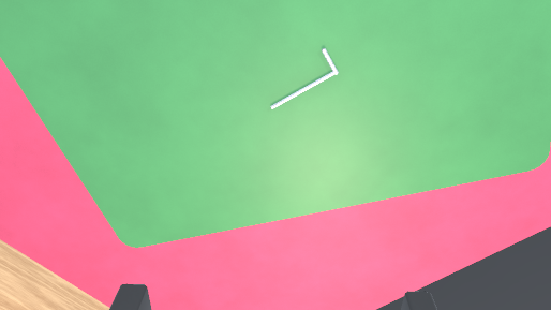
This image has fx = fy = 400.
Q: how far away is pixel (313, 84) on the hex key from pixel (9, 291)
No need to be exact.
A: 0.52 m.
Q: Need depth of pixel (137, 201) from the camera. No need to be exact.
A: 0.36 m.
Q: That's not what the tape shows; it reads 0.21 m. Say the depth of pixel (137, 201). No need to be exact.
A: 0.21 m.
